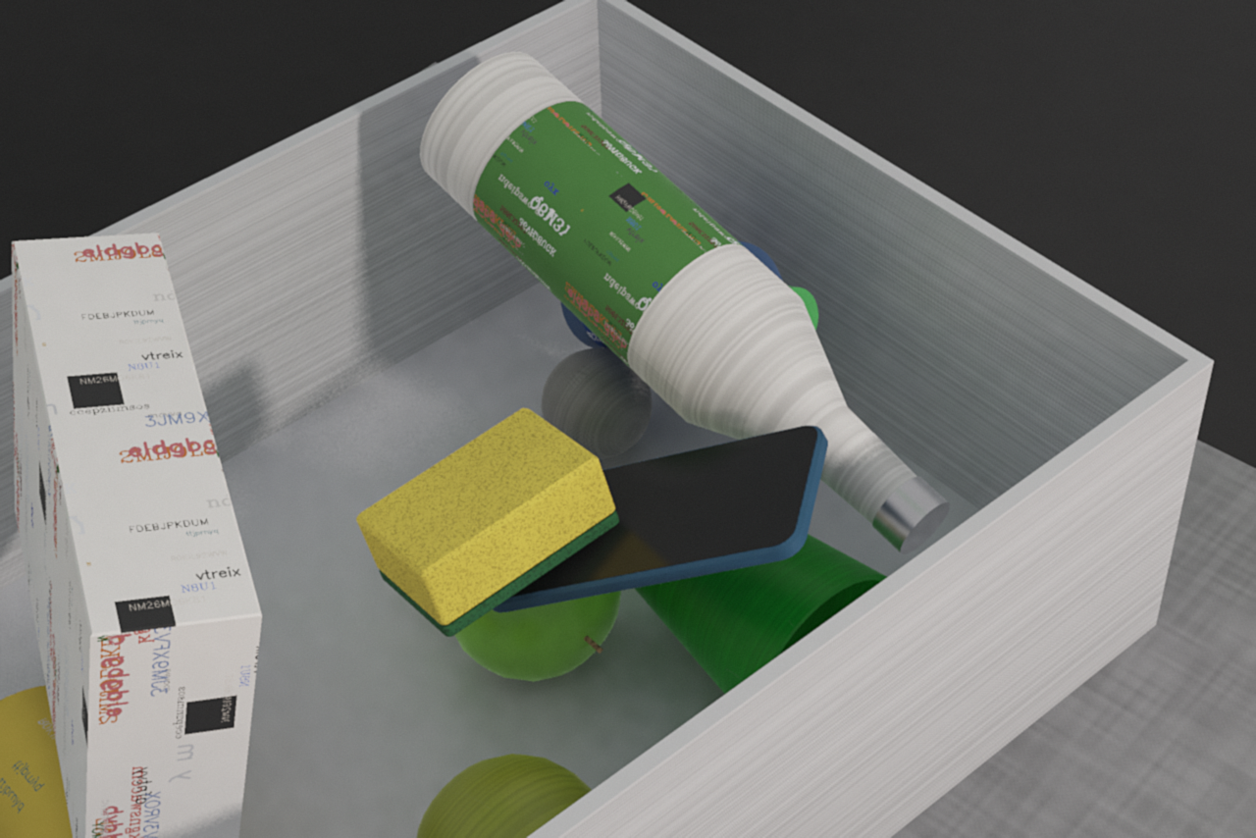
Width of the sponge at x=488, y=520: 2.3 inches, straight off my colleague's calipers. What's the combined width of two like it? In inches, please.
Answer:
4.6
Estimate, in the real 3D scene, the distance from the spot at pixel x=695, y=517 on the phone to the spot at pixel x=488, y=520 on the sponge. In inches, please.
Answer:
3
